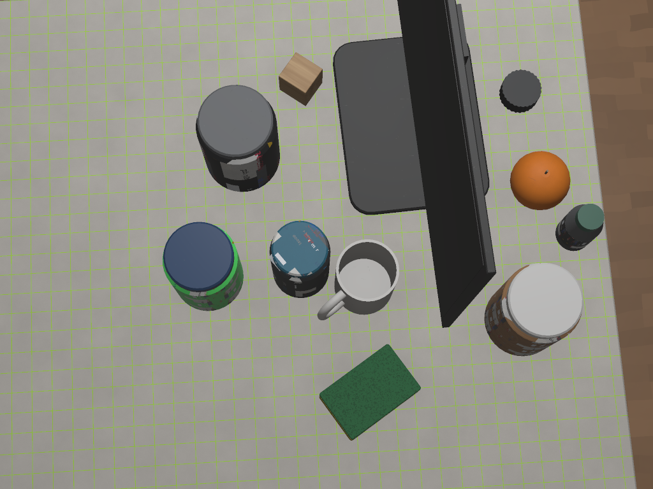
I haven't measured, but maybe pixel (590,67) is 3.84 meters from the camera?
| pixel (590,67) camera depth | 2.2 meters |
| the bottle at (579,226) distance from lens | 1.26 meters |
